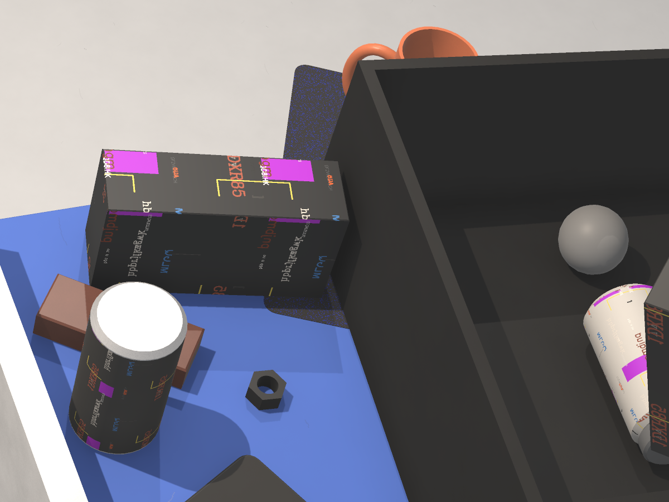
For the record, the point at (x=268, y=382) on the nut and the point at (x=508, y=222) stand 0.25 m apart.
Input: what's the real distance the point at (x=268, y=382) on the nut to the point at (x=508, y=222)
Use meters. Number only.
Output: 0.25
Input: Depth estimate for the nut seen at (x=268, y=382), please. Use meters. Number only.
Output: 1.26
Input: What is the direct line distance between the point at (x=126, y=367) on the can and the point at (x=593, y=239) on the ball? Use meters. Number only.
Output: 0.39
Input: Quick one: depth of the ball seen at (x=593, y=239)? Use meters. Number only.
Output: 1.36
